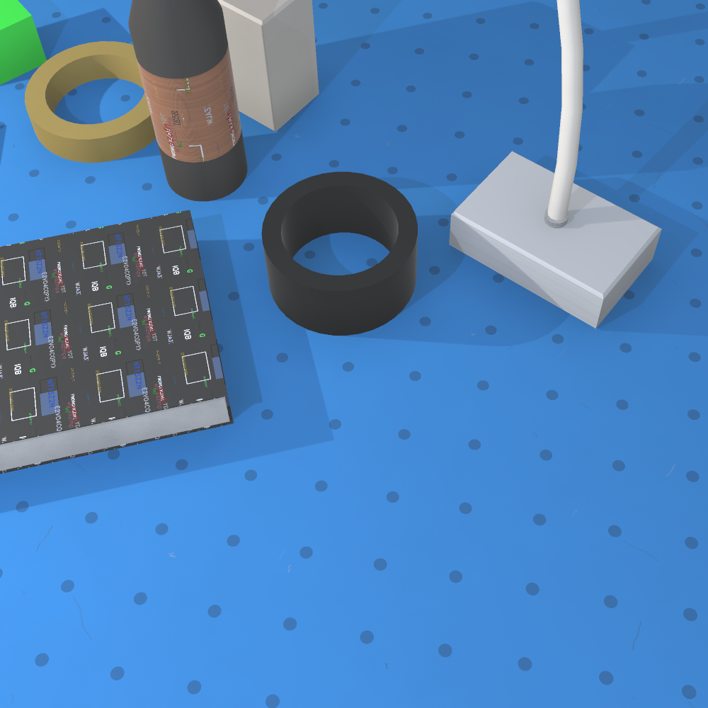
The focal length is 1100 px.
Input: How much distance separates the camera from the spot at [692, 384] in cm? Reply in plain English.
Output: The scene depth at the spot at [692, 384] is 69.1 centimeters.
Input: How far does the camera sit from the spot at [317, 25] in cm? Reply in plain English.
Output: The camera sees the spot at [317, 25] at a depth of 89.4 centimeters.
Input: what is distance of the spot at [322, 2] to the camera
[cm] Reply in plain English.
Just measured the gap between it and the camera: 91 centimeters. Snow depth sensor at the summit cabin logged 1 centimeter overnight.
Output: The z-distance from the camera to the spot at [322, 2] is 91 centimeters.
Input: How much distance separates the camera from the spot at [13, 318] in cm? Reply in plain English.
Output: The distance from the camera to the spot at [13, 318] is 69.5 centimeters.
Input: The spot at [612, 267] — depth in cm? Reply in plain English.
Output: The spot at [612, 267] is at a depth of 70 centimeters.
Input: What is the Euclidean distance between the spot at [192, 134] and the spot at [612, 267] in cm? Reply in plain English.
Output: The 3D distance between the spot at [192, 134] and the spot at [612, 267] comes to 29 centimeters.
